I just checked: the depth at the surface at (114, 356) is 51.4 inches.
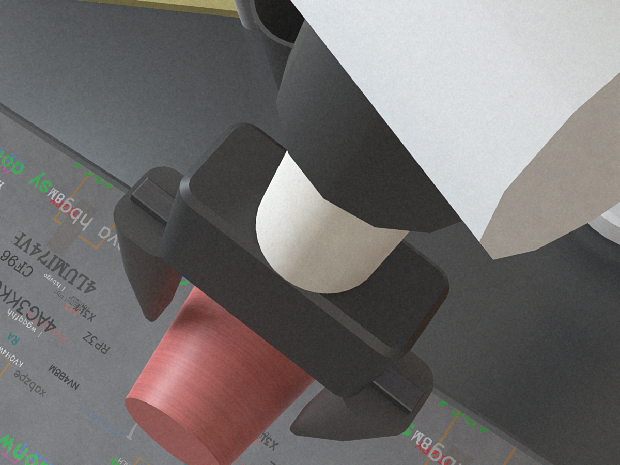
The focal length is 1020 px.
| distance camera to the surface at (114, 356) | 51.4 inches |
